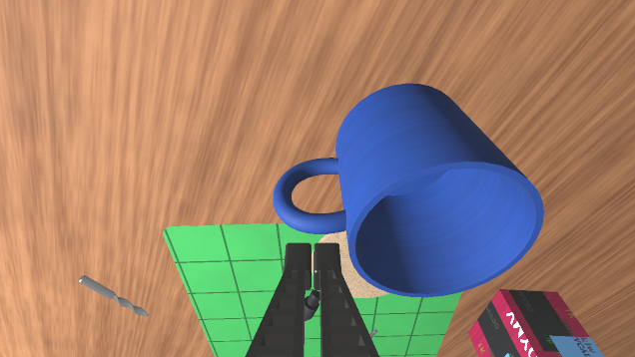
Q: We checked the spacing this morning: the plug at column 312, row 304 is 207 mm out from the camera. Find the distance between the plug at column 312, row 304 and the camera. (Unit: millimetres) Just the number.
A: 207
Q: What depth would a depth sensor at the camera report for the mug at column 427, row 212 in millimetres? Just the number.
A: 148
